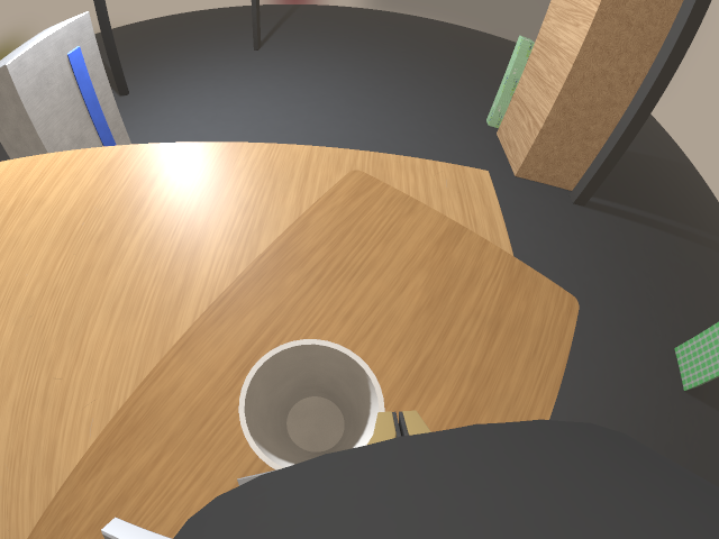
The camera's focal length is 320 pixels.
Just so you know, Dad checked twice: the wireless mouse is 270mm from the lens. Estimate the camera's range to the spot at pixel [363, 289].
approximately 311mm

